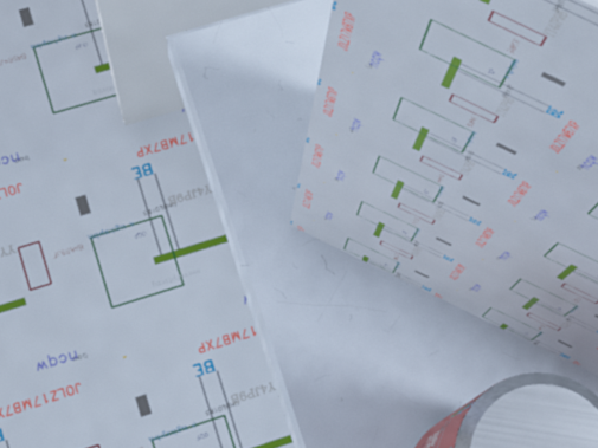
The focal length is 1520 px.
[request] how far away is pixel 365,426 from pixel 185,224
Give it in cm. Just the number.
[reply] 73.9
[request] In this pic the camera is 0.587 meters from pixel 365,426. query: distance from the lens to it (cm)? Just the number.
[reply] 58.7
